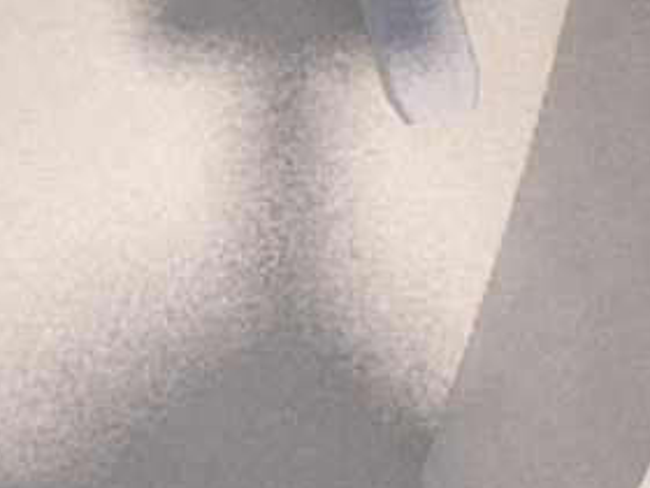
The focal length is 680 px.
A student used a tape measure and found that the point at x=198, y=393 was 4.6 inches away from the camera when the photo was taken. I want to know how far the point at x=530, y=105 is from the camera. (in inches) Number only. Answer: 4.5
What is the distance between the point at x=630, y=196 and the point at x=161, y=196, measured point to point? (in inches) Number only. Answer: 2.9
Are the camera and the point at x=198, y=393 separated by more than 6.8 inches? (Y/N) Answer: N
